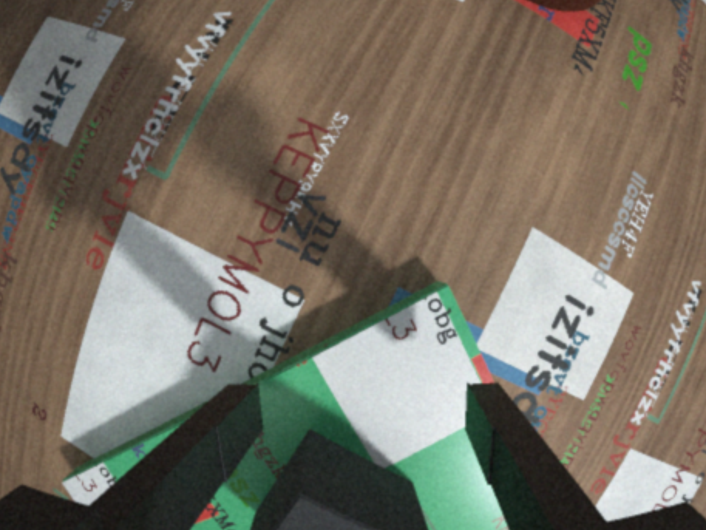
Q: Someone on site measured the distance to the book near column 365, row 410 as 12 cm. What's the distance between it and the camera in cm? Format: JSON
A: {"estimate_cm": 12}
